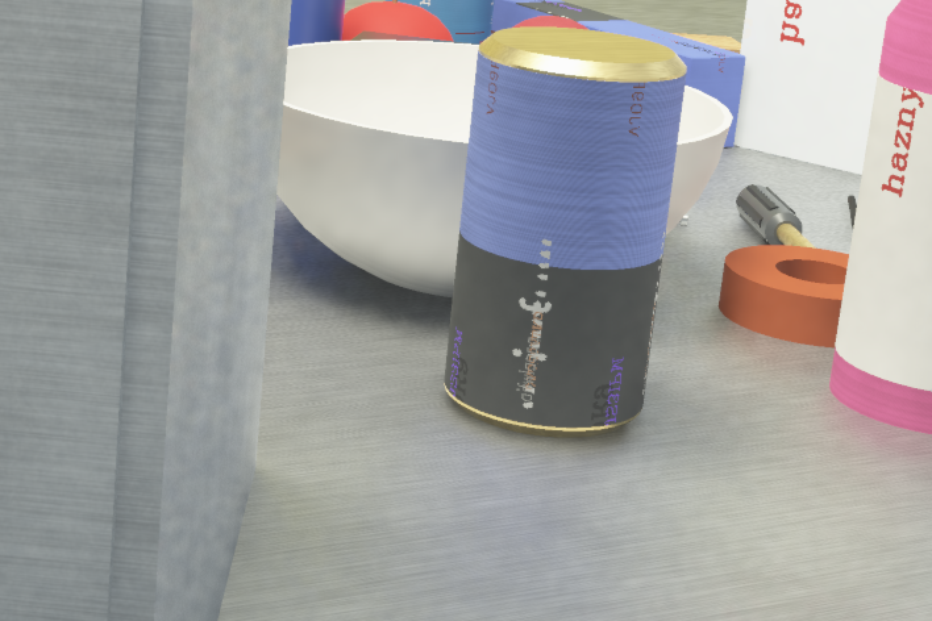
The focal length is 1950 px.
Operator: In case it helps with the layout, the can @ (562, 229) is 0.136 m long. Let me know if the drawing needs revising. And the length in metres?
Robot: 0.136 m
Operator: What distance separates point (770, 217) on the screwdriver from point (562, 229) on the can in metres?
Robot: 0.295 m
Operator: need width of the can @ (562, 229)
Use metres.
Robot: 0.067 m
